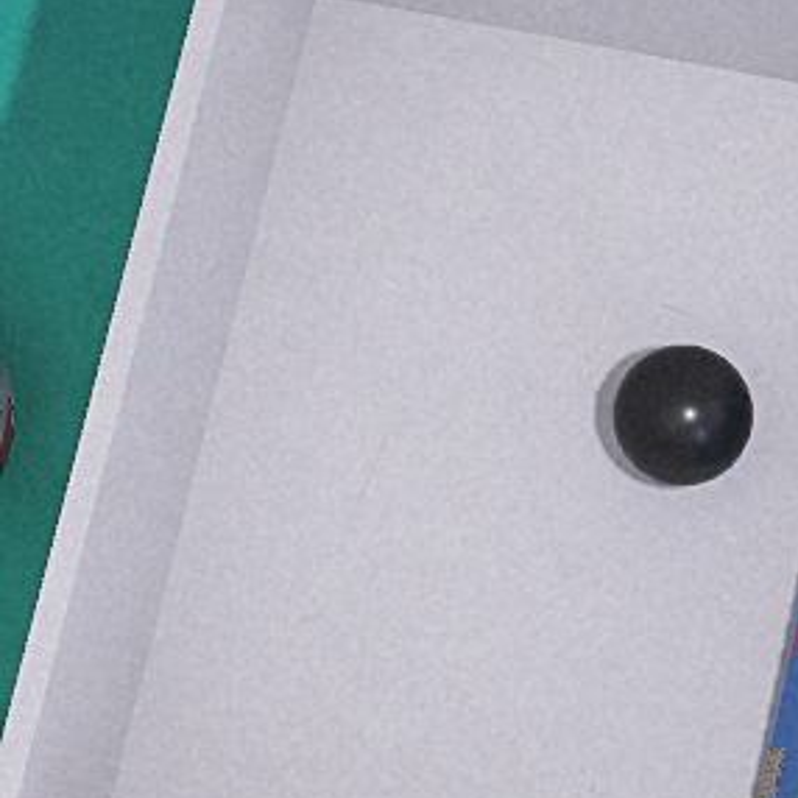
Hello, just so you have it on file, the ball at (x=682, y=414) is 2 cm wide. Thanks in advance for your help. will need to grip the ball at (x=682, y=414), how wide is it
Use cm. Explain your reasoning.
True size = 2.0 cm, as given
No estimate is needed, so the answer is 2.0 cm.
